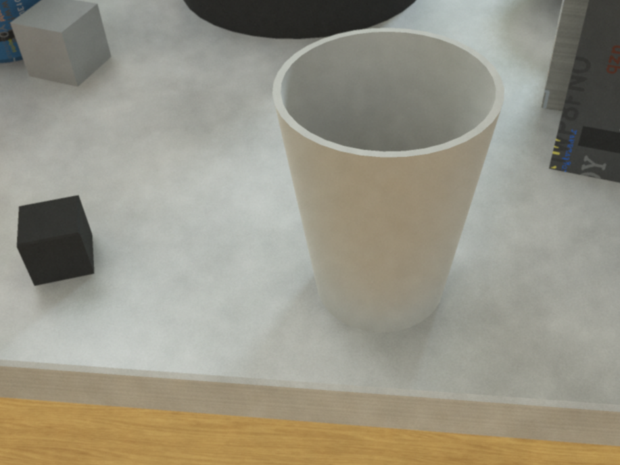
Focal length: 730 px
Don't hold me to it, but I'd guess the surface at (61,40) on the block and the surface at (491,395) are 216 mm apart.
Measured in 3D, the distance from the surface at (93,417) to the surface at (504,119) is 1121 mm.
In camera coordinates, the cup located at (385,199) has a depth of 257 mm.
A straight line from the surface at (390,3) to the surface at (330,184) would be 300 mm long.
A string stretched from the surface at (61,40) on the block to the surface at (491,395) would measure 334 mm.
